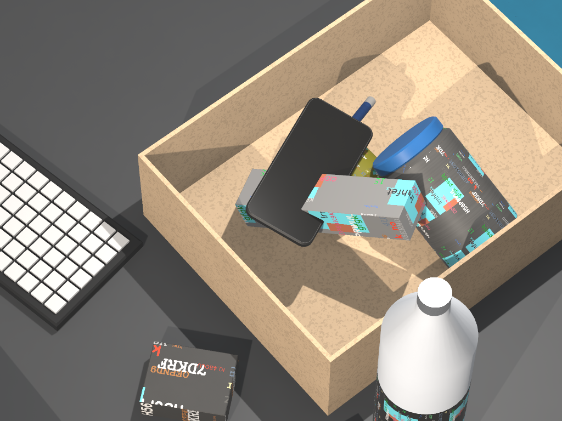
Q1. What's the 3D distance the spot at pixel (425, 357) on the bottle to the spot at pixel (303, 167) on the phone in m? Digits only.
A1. 0.34

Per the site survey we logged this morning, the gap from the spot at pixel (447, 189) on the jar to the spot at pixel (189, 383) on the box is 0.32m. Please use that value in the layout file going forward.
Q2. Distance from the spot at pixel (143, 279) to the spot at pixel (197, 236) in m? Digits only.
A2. 0.1

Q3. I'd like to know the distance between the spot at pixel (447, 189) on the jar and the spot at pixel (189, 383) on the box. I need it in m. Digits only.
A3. 0.32

